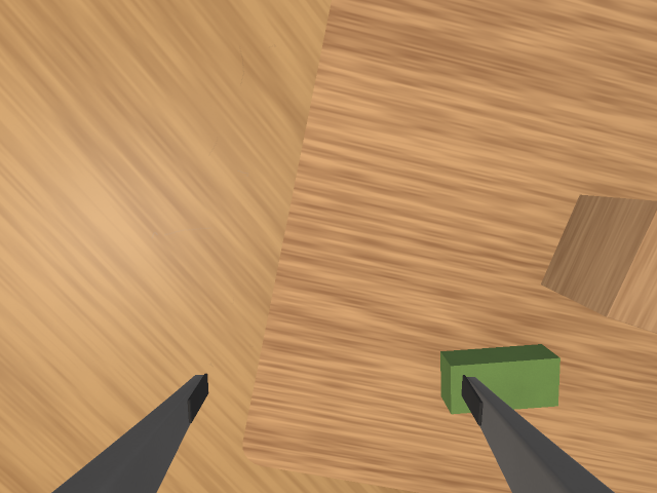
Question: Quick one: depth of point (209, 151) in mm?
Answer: Roughly 223 mm from the viewpoint.

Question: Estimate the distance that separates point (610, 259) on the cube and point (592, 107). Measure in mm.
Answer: About 89 mm, straight-line.

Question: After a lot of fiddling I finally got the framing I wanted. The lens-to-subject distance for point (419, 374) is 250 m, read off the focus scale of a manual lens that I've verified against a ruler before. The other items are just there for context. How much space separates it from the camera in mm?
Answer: I think there's been a mix-up: it looks like 249 mm, not 250 m.

